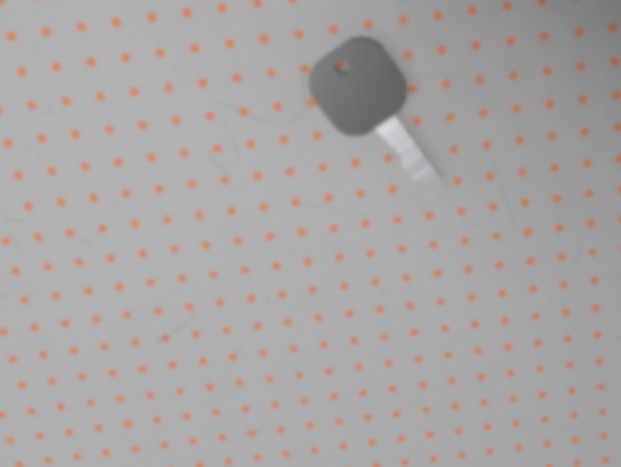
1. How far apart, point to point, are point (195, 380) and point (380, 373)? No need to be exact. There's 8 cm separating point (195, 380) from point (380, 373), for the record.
8 cm
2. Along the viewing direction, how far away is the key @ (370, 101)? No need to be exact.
33 cm
